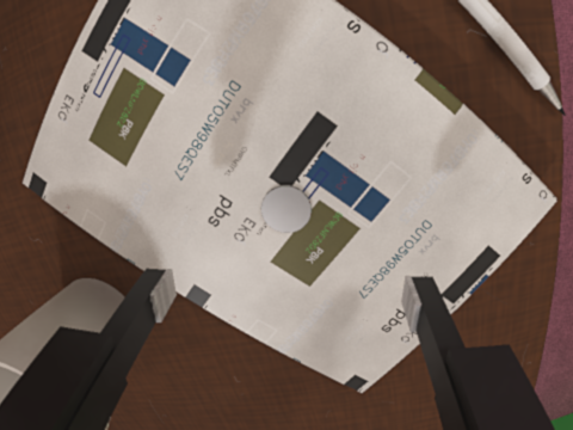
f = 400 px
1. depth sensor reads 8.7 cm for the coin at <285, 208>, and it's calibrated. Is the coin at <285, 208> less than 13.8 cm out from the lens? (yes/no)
Yes
